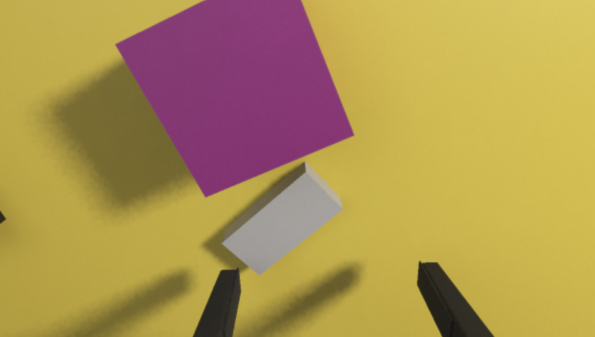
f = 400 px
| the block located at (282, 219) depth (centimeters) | 15.8 |
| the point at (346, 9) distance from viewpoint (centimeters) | 14.1 |
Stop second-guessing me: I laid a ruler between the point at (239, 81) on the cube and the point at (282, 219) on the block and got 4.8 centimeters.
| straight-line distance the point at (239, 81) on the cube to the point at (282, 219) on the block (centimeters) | 4.8 |
